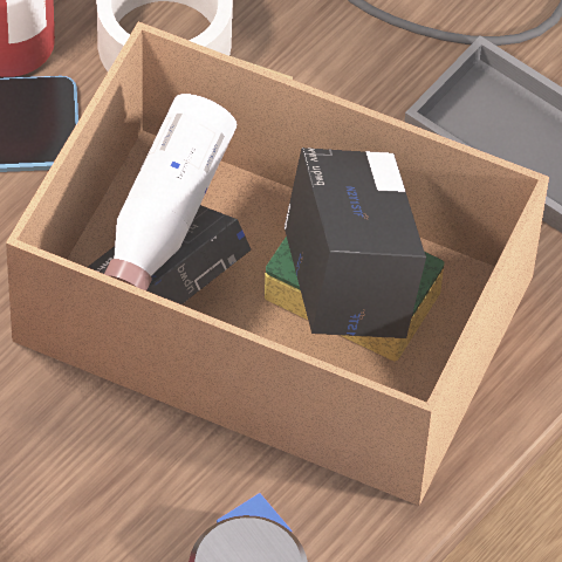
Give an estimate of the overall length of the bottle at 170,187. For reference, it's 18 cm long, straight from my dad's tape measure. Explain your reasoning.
True size = 18.0 cm (as stated)
No estimate is needed, so the answer is 18.0 cm.
